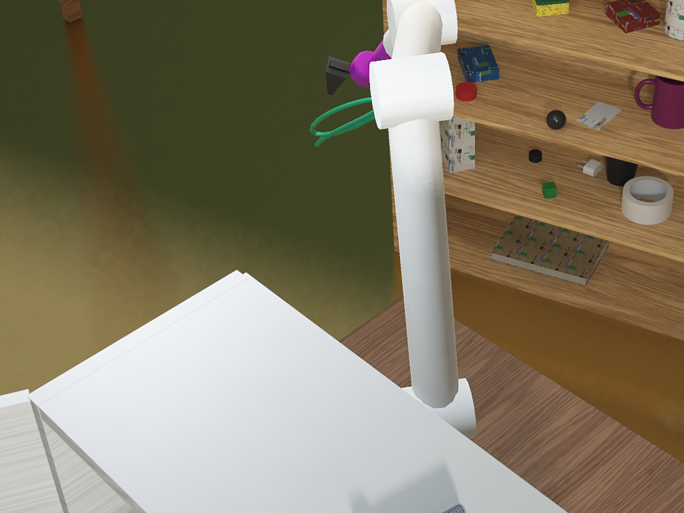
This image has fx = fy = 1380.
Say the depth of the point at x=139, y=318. Looks like 10 ft.
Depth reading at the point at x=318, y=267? Estimated at 10 ft.
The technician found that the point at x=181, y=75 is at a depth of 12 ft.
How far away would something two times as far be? It works out to 24 ft.
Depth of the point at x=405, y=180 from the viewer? That's 5 ft.
